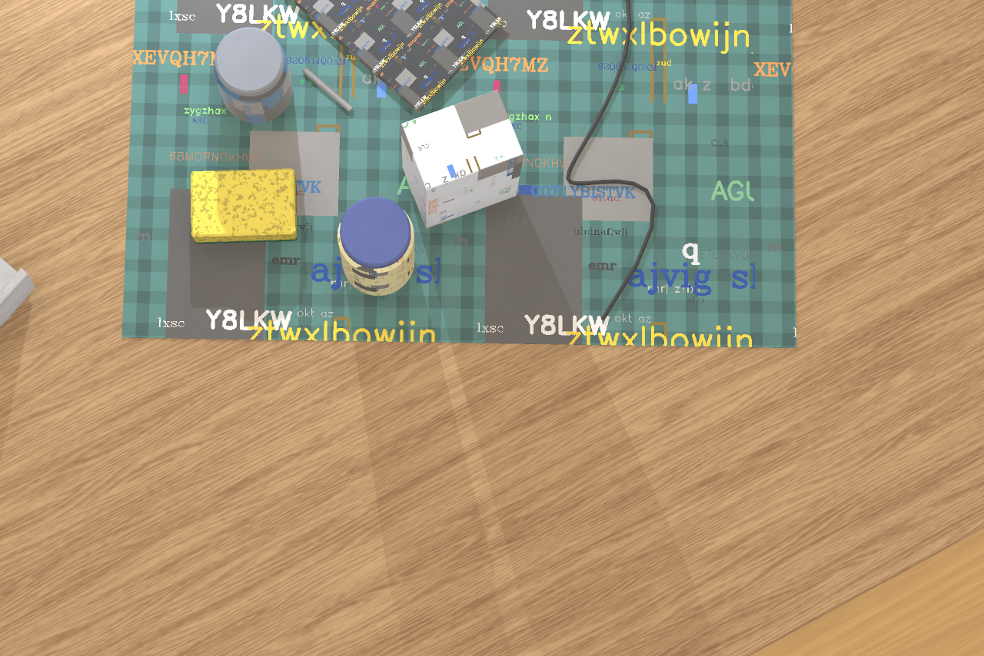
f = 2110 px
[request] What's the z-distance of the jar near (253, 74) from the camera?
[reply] Approx. 6.4 ft
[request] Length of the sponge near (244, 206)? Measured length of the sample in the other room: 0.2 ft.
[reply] Approx. 0.3 ft
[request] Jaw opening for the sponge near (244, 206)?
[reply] Approx. 0.2 ft
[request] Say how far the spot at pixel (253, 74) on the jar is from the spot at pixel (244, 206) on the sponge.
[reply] Approx. 0.4 ft
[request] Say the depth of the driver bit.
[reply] Approx. 6.7 ft
